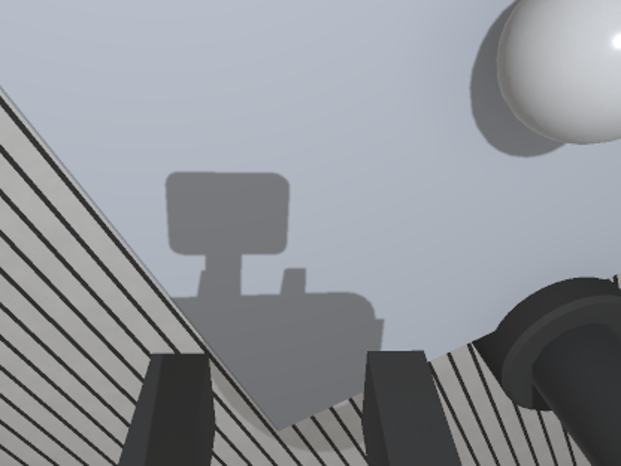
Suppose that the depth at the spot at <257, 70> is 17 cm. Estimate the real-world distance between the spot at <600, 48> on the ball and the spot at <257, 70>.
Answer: 9.3 cm
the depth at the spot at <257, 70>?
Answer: 17 cm
